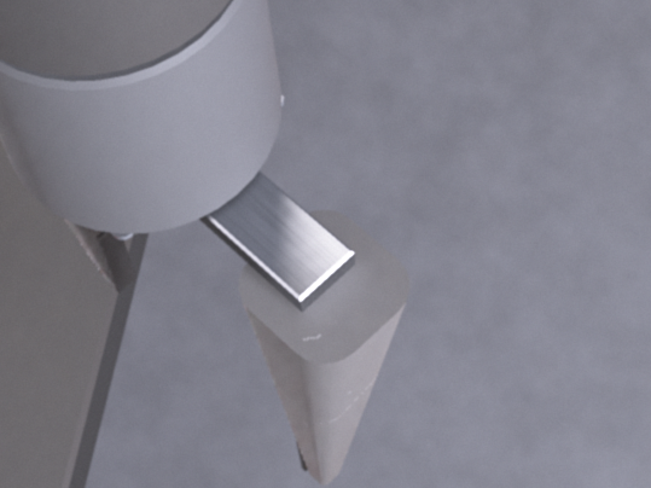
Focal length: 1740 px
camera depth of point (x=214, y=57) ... 304 mm
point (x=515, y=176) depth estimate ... 1280 mm
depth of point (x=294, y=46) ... 1317 mm
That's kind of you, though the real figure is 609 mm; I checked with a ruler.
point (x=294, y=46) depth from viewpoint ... 609 mm
